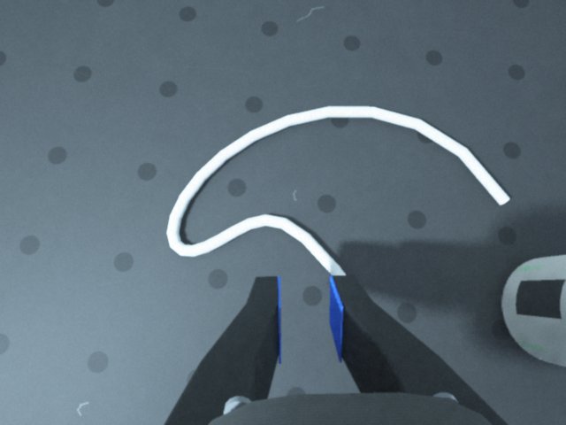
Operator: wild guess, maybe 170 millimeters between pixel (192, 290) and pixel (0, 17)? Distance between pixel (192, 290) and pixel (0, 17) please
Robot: 199 millimeters
